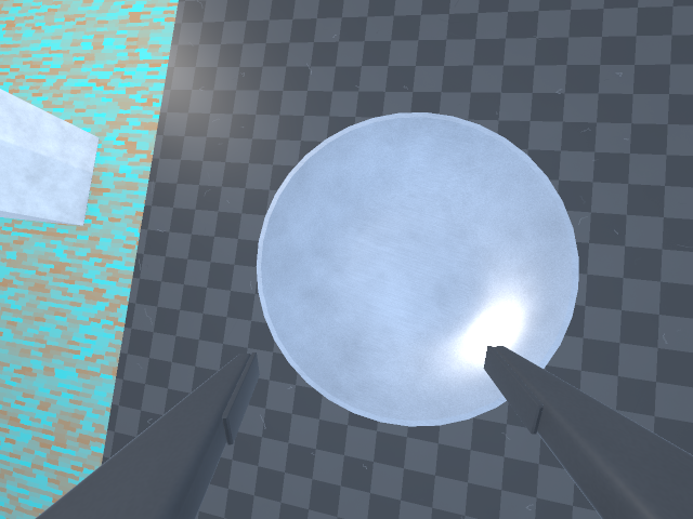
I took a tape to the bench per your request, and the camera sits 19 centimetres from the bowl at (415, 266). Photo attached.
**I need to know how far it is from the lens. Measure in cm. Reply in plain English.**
The camera is separated from the bowl at (415, 266) by 19 centimetres.

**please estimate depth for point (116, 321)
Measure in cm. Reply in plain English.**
Along the camera's viewing axis, point (116, 321) is 122.6 centimetres out.

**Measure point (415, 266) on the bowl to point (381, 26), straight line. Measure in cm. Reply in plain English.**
The vector from point (415, 266) on the bowl to point (381, 26) has a length of 18.6 centimetres.

